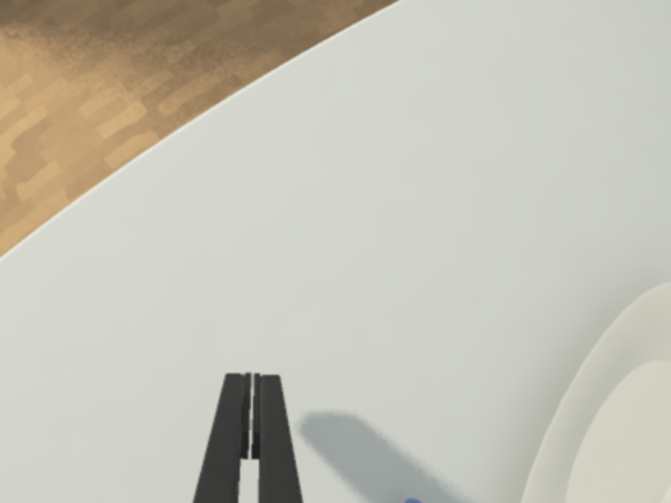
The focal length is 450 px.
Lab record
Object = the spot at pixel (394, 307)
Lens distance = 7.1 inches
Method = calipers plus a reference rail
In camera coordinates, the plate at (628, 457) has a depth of 8.1 inches.
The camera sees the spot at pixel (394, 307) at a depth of 7.1 inches.
